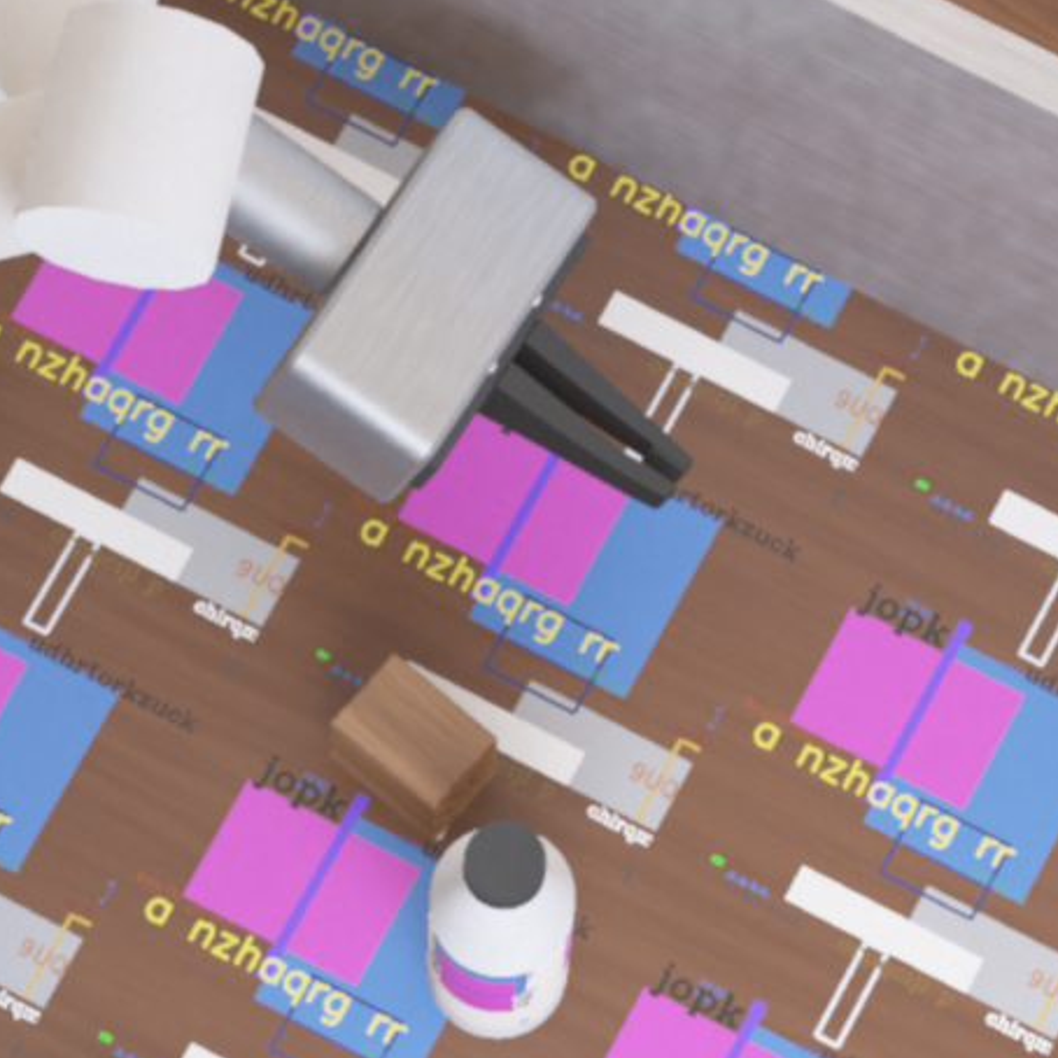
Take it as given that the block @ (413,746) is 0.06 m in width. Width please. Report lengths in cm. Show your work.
Actual span ≈ 6.0 cm, as given
No estimate is needed, so the answer is 6.0 cm.
